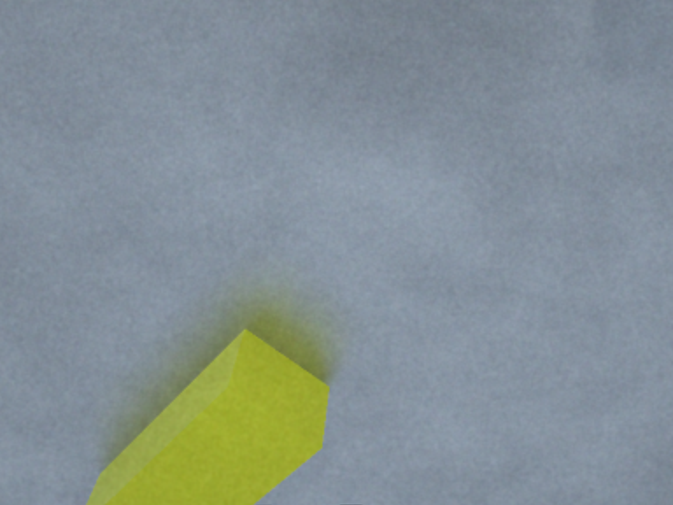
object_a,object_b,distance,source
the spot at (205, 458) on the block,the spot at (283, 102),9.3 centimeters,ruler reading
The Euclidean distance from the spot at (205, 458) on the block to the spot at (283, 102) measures 9.3 centimeters.
